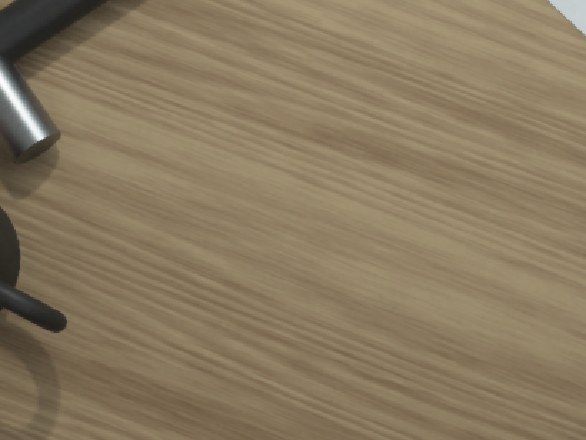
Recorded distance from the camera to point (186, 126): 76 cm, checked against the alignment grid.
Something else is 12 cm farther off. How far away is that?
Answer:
88 cm
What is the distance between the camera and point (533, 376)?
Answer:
74.9 cm
